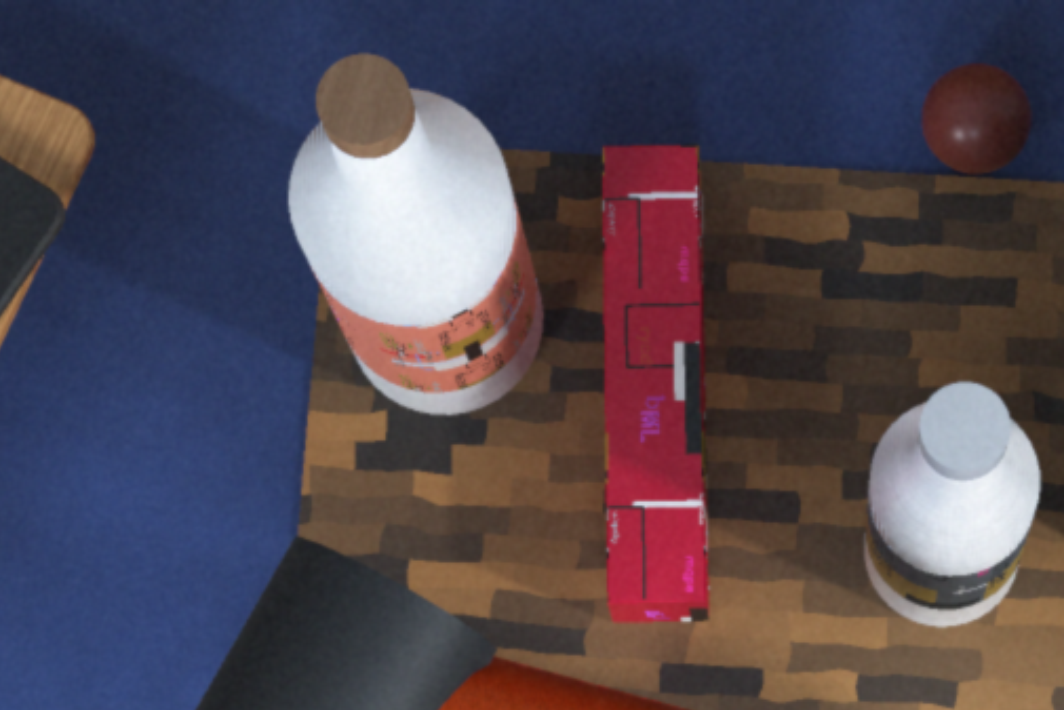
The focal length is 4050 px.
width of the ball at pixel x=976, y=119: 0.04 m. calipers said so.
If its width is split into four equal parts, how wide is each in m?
0.01 m
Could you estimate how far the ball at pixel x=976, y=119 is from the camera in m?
1.51 m
